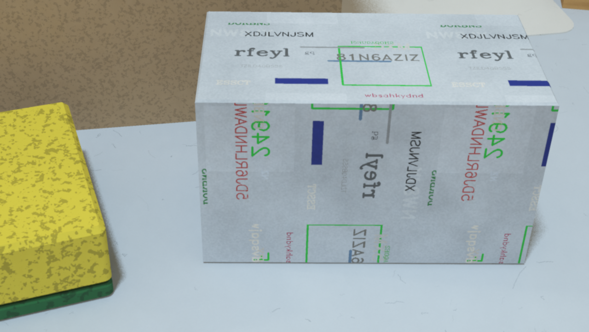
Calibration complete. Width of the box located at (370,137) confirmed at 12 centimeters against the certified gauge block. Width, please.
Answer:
12 centimeters
